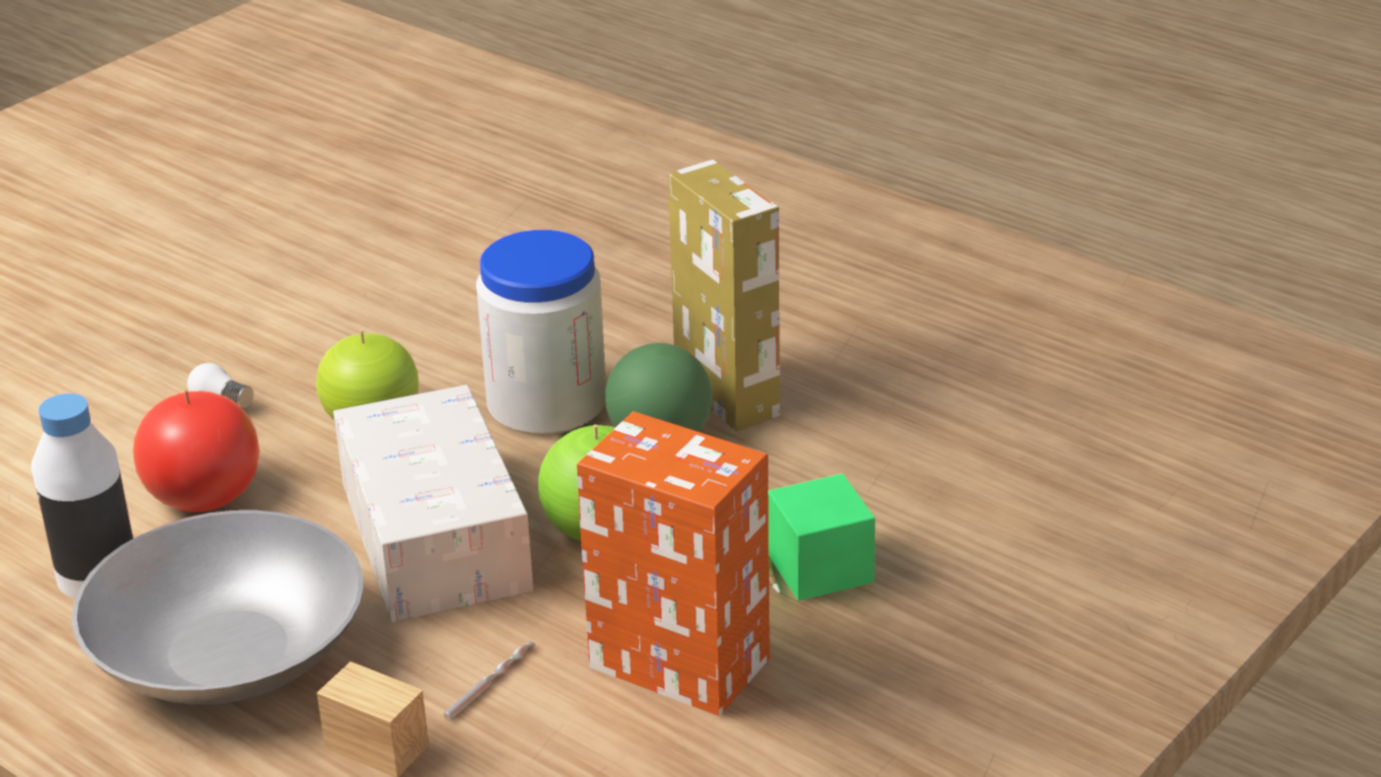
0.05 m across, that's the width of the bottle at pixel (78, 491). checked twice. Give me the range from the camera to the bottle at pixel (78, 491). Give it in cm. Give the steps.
Real span = 5.0 cm (your figure)
Edges: (38, 501), (122, 485)
Apparent span = sqrt((122 - 38)^2 + (501 - 485)^2) = 86 px
Focal length ≈ 2300 px
Distance from the camera = focal length * real span / apparent span = 2300 * 5.0 / 86 = 133.7 cm
